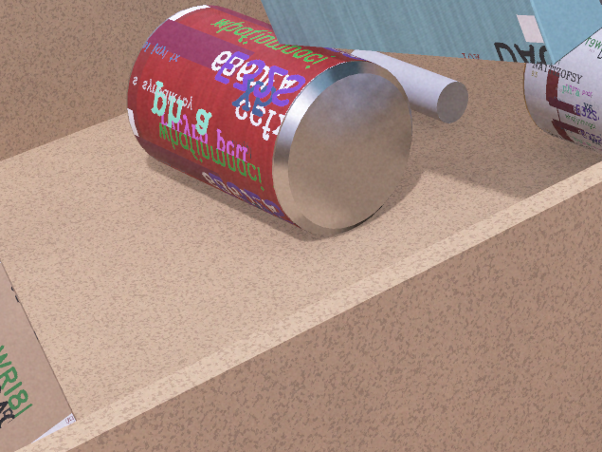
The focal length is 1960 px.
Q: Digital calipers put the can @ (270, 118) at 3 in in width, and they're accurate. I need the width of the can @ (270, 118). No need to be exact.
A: 3 in wide.
